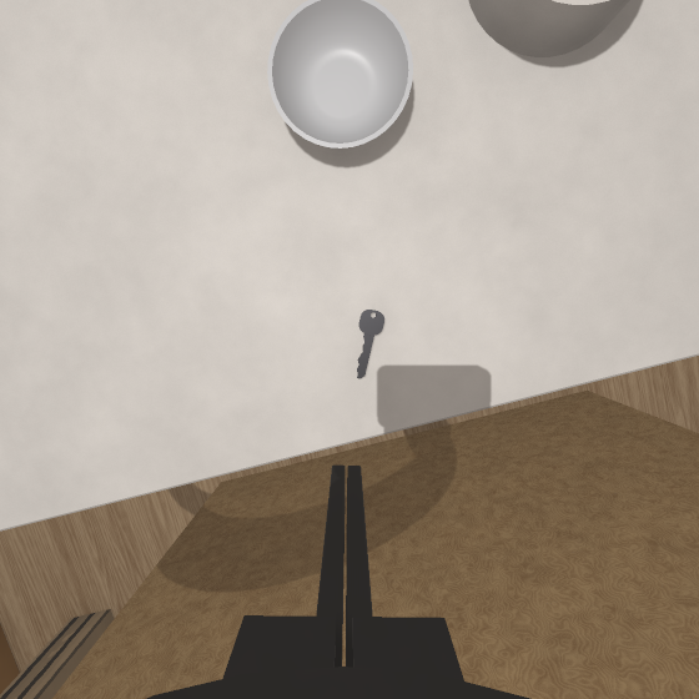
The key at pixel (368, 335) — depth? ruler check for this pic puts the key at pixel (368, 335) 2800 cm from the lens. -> Roughly 29.3 cm. The 2800 cm figure must have the wrong number or unit.
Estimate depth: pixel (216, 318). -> Its depth is about 29.8 cm.
